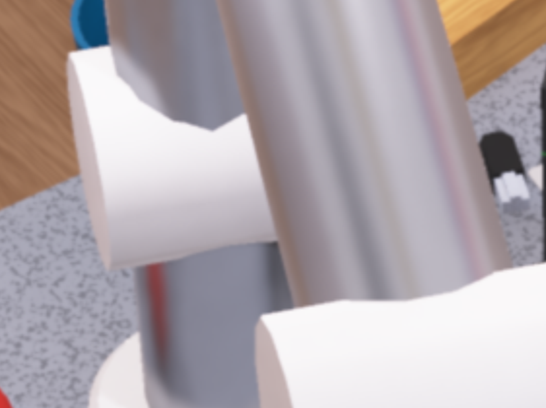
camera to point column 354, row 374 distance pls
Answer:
1.23 m
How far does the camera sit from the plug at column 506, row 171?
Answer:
1.92 m
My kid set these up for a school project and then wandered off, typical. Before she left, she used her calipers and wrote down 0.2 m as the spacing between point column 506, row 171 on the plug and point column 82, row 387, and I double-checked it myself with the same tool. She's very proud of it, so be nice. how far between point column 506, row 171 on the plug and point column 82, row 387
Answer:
0.2 m
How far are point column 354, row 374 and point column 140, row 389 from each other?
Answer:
0.57 m
